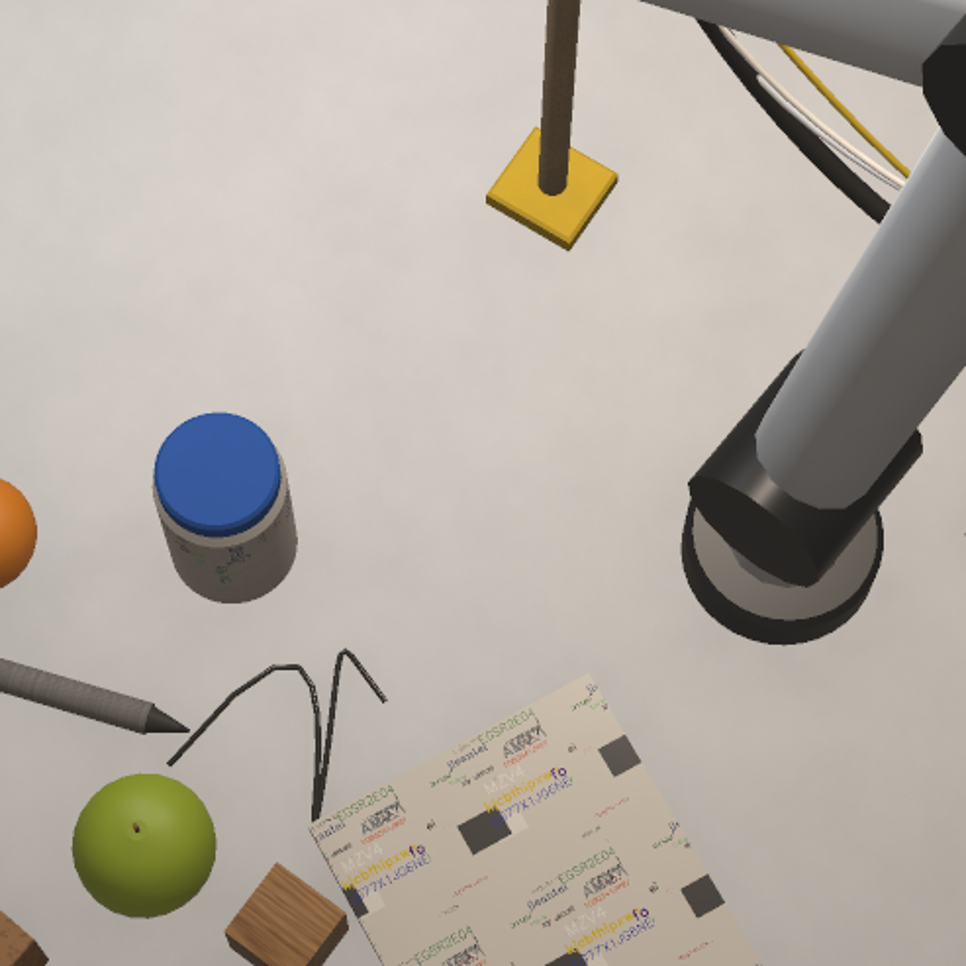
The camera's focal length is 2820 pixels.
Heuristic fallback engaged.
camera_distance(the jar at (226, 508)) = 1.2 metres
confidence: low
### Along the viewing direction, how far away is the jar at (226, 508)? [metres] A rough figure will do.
approx. 1.4 metres

